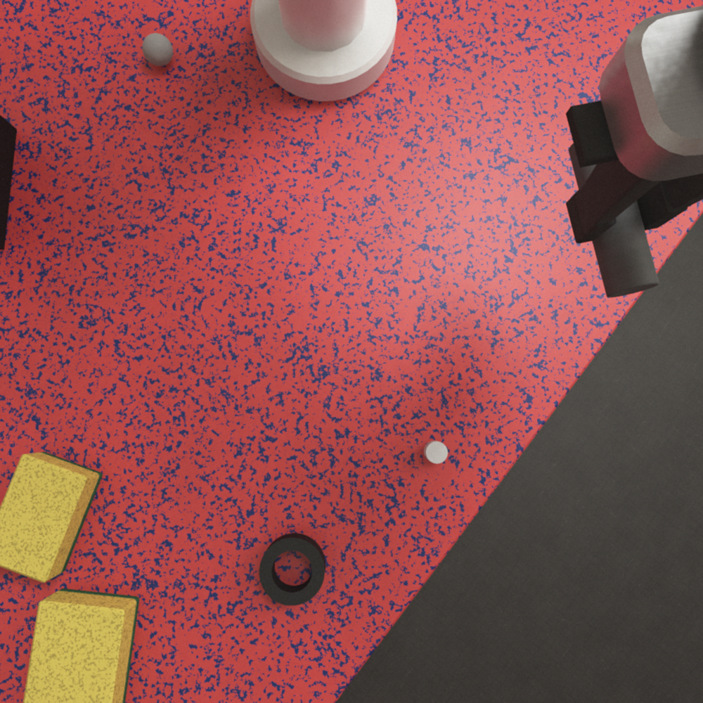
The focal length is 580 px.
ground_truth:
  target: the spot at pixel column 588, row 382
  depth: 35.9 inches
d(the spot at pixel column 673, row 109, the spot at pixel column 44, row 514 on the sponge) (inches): 14.4
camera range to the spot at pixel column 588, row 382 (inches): 35.9
